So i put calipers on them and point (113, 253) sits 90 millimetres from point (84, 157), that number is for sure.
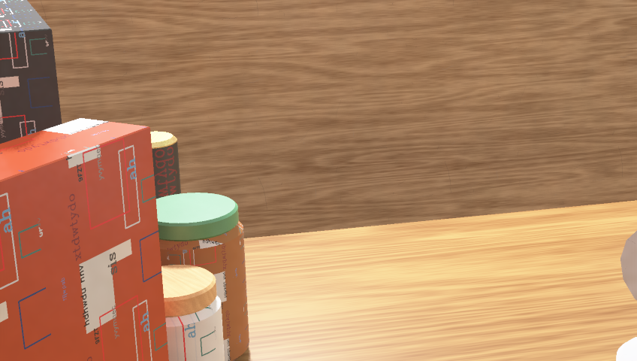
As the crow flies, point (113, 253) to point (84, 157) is 90 millimetres.
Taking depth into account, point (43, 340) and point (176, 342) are 189 millimetres apart.
